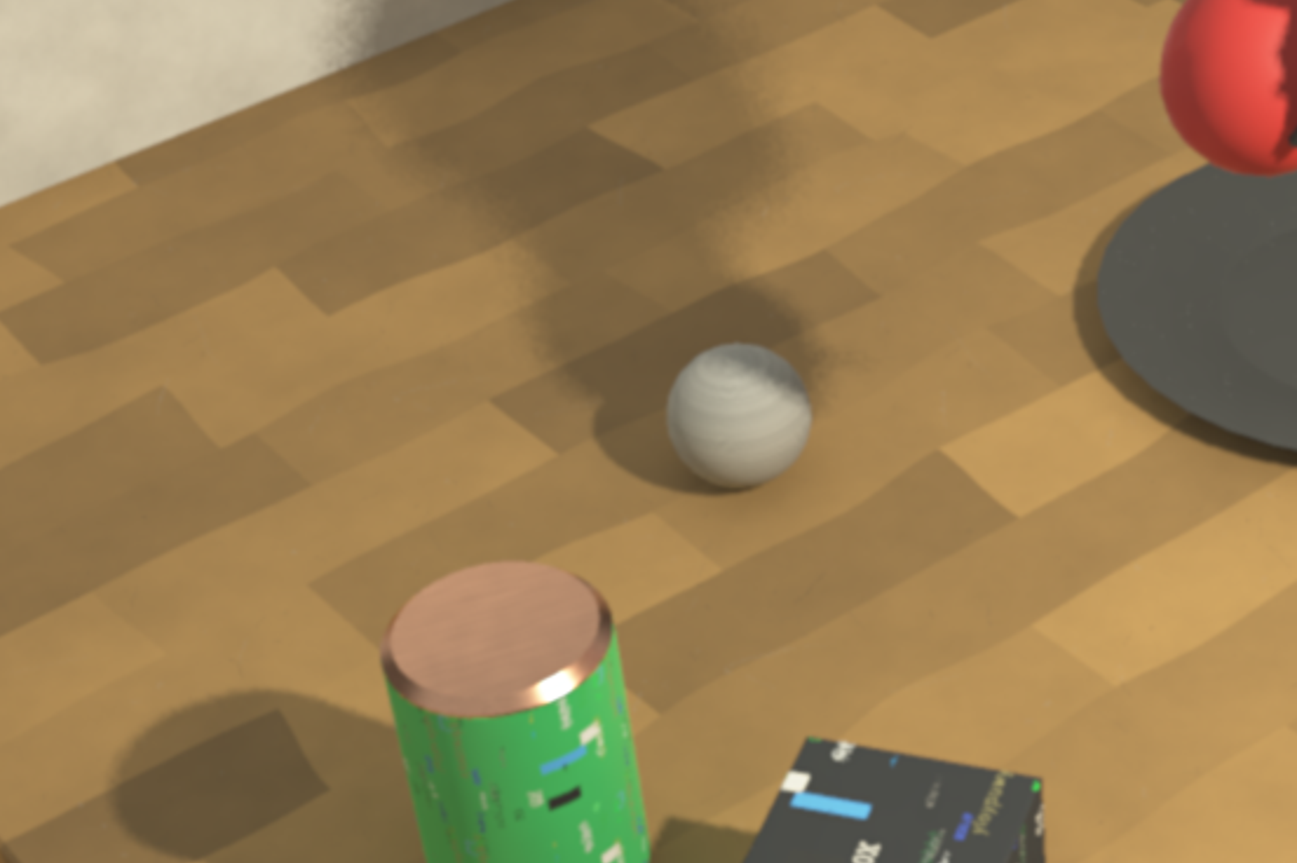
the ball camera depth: 44.1 inches.
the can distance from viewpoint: 35.8 inches.
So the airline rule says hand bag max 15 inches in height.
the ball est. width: 2.2 inches.
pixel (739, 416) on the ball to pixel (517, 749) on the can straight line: 9.5 inches.
